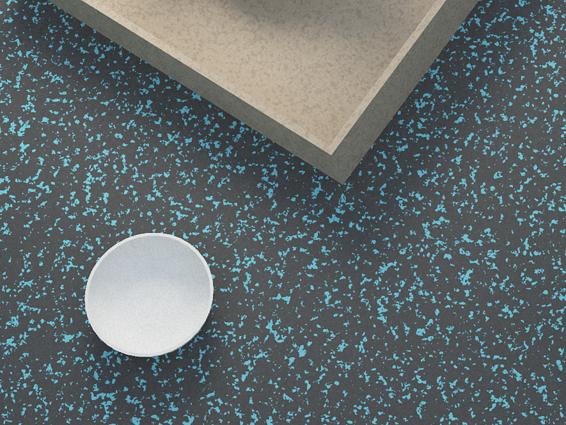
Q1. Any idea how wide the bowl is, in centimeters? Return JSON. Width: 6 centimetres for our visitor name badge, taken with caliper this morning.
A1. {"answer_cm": 12}

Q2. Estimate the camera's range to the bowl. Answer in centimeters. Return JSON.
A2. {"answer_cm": 234}

